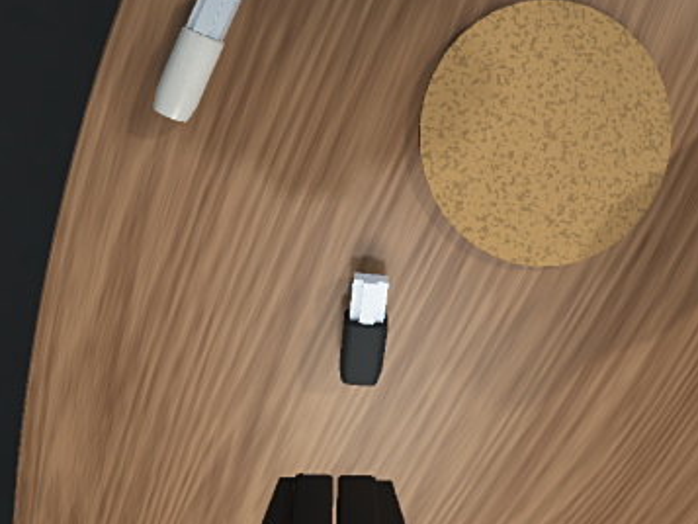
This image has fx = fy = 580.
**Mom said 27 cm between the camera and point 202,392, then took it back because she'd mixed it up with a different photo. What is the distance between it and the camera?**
About 22.3 cm

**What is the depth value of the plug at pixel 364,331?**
About 19.5 cm

